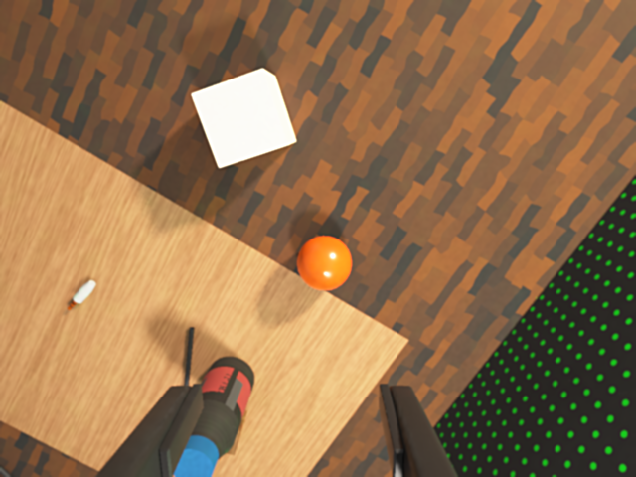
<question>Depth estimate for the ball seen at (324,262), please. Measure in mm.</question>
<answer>~319 millimetres.</answer>
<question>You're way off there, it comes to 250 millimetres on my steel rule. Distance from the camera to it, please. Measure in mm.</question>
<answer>250 millimetres.</answer>
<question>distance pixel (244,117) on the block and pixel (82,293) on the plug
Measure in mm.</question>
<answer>~173 millimetres.</answer>
